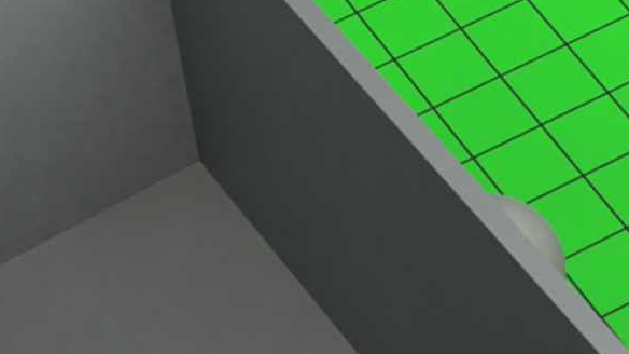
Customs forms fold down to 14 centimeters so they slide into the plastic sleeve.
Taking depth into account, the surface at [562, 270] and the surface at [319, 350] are 9.4 centimeters apart.
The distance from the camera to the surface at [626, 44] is 114.6 centimeters.
